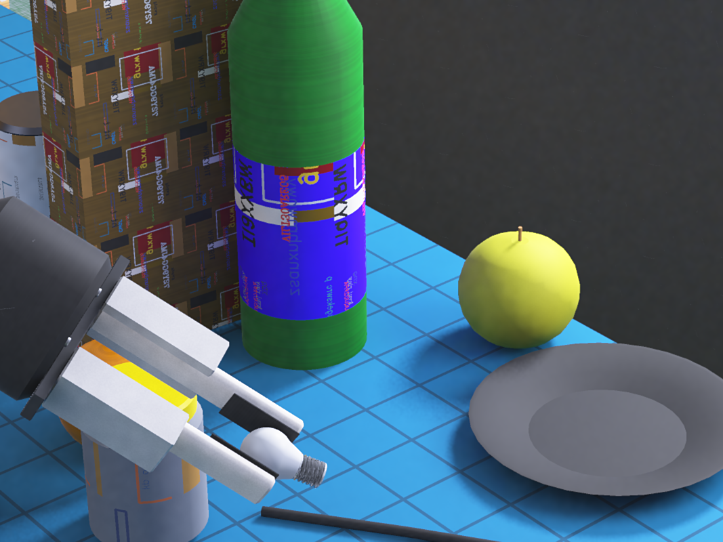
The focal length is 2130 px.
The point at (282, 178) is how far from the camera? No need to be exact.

1.39 m

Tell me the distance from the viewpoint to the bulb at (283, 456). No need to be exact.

1.03 m

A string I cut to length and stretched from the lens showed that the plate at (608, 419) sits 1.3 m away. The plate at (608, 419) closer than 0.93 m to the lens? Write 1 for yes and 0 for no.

0

